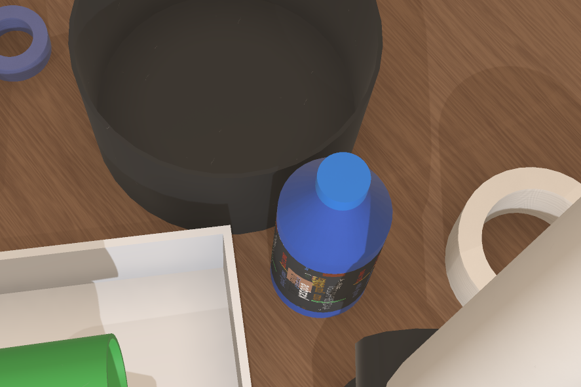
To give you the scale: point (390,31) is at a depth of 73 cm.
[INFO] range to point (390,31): 73 cm.
